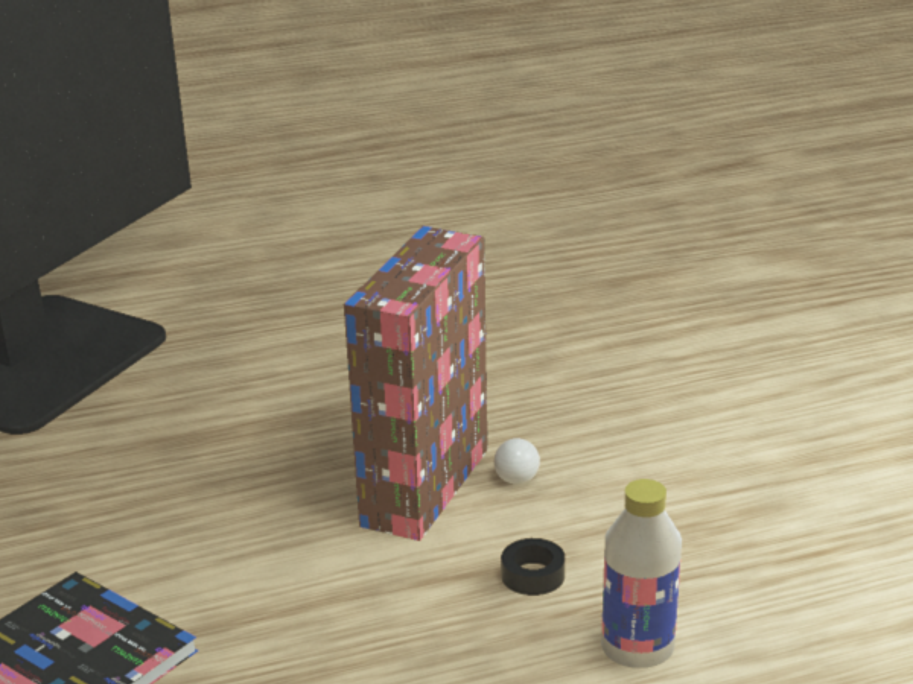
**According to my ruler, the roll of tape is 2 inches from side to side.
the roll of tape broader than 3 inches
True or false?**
False

